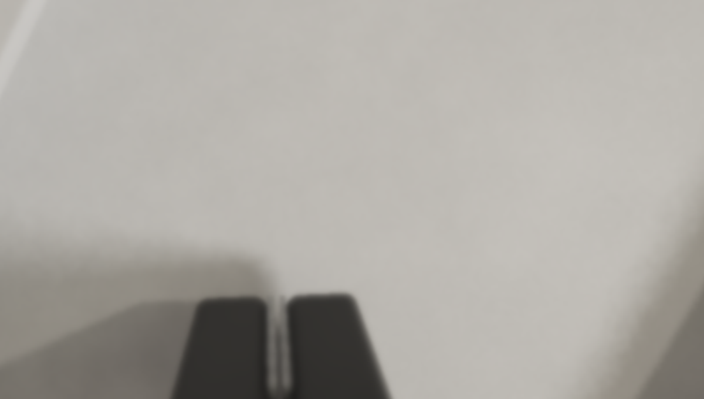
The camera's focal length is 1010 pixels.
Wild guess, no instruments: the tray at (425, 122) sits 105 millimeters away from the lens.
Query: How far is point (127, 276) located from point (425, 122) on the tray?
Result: 39 millimeters.
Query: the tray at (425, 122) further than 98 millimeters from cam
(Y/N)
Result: Y.
